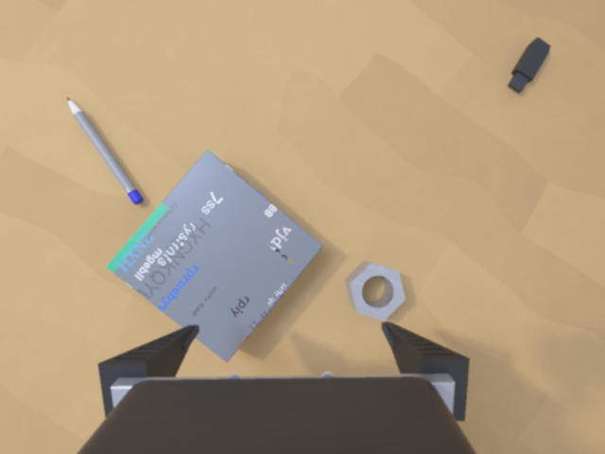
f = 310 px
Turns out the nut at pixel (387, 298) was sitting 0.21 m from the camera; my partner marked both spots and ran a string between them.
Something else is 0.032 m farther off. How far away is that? 0.242 m
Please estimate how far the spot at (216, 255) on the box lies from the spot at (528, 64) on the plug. about 0.256 m
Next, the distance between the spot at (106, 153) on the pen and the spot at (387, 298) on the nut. about 0.209 m
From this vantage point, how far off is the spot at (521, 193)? about 0.228 m
